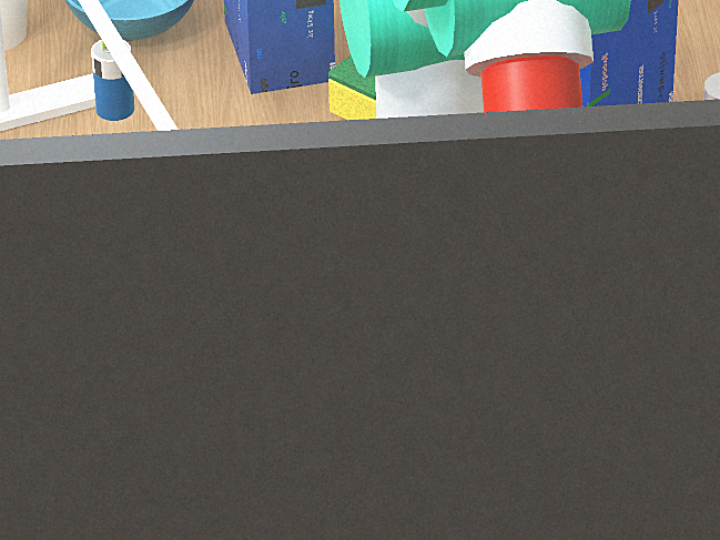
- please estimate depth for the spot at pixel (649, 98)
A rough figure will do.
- Around 252 cm.
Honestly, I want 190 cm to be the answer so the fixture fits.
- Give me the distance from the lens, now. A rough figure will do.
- Around 252 cm.
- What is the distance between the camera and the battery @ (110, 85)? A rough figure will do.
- Around 225 cm.
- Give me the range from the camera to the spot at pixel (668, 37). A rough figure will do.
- Around 250 cm.
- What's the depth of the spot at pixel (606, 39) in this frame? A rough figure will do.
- Around 243 cm.
